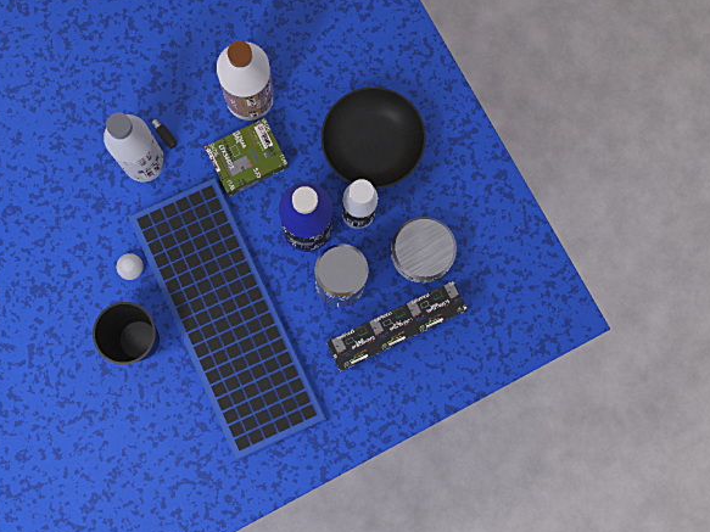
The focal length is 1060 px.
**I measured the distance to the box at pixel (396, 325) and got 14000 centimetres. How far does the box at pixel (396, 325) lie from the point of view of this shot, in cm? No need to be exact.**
About 137 centimetres, going by the photo. Is 14000 centimetres a typo?

